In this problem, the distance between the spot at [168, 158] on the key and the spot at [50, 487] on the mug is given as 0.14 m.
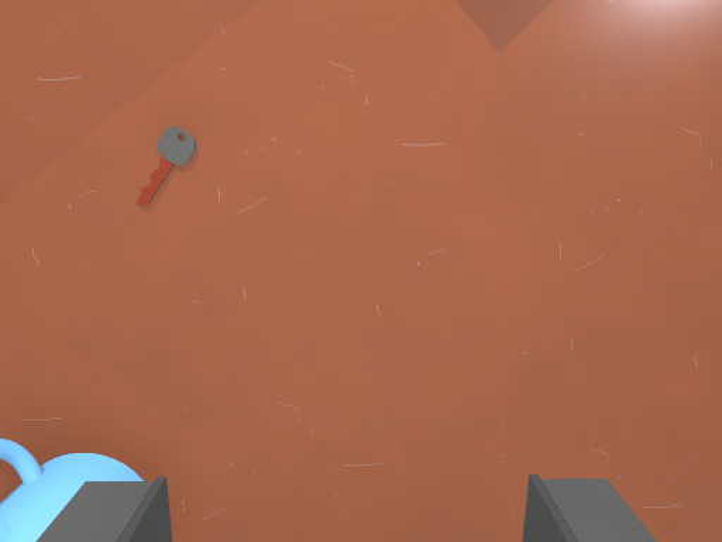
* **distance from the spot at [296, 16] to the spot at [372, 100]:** 0.04 m
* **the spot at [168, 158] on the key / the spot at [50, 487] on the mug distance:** 0.14 m
